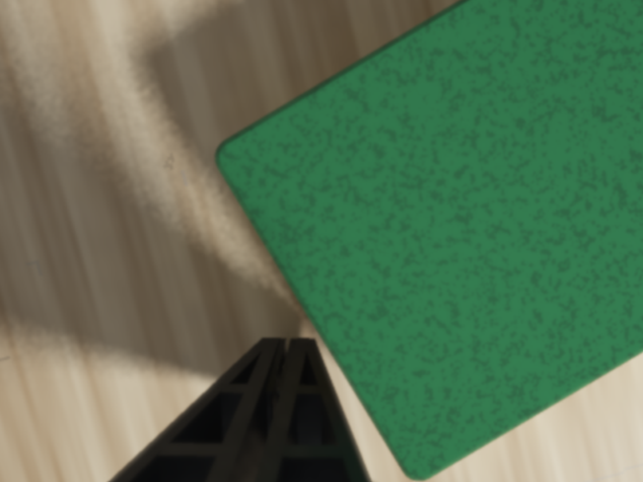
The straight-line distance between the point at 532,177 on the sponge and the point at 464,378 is 36 millimeters.
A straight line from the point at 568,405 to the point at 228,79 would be 111 millimeters long.
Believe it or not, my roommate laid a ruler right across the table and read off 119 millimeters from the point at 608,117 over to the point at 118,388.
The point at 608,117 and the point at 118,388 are 119 millimeters apart.
